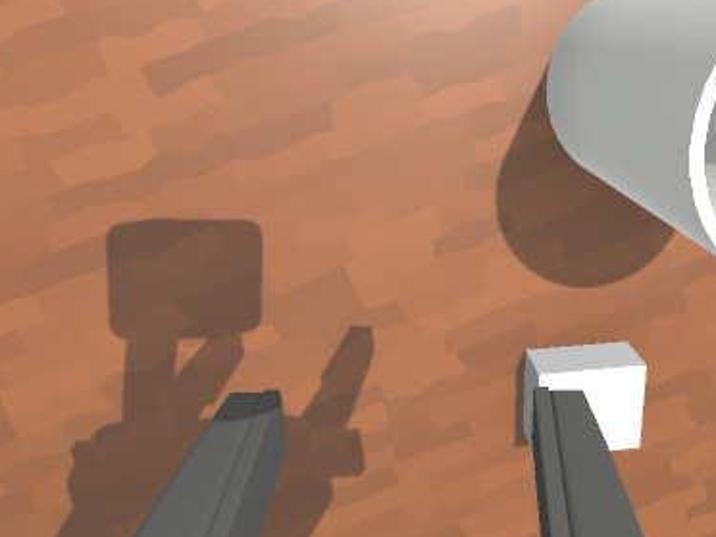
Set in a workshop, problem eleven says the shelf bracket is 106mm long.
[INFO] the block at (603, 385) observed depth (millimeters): 241
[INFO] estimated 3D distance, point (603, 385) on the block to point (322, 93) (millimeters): 138
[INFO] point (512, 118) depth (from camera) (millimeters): 230
